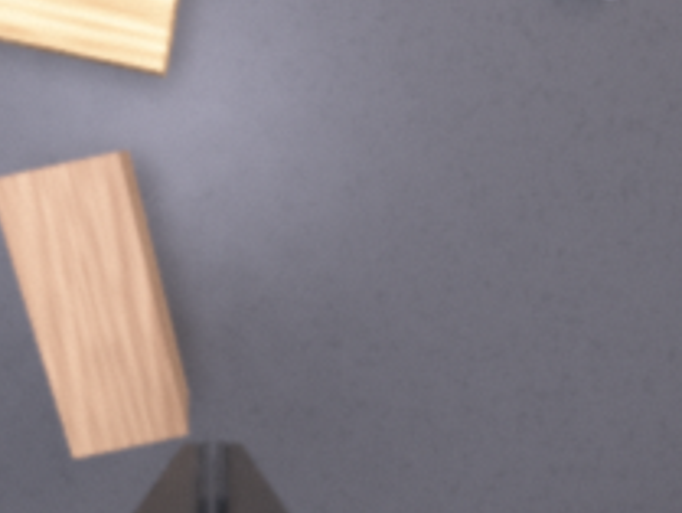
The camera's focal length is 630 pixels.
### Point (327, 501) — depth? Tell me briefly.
It's roughly 236 millimetres from the lens.

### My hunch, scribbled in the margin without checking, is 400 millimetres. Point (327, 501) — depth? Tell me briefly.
Depth: 236 millimetres.

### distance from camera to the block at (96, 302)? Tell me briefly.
Around 172 millimetres.

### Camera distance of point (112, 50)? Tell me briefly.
About 170 millimetres from the camera.

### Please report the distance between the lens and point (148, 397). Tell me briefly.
Roughly 181 millimetres from the viewpoint.

